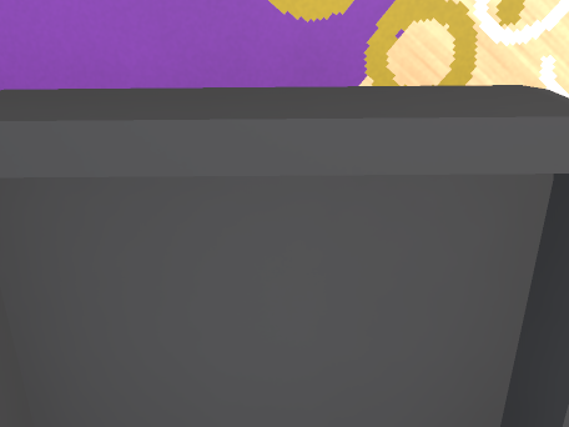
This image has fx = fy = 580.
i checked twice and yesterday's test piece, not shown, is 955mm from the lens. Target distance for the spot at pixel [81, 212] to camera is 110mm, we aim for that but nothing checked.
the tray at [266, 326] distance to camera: 105mm
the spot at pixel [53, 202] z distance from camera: 95mm
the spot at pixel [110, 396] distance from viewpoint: 110mm
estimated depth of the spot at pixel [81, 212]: 96mm
